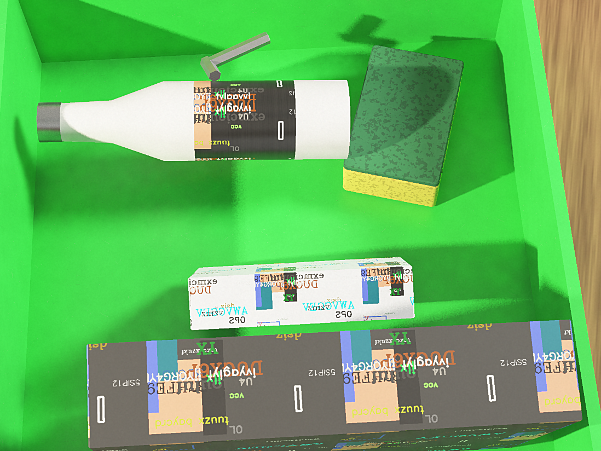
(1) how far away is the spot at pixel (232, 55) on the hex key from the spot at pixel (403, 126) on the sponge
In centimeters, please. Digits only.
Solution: 14.3
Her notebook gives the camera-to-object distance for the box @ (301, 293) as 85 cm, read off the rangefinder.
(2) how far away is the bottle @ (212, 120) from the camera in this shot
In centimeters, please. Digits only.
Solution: 91
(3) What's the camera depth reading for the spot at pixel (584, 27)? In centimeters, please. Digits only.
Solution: 105.4
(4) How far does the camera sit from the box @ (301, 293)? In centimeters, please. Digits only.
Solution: 85
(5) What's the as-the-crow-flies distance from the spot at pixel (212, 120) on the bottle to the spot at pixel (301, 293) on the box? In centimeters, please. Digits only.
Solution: 15.2
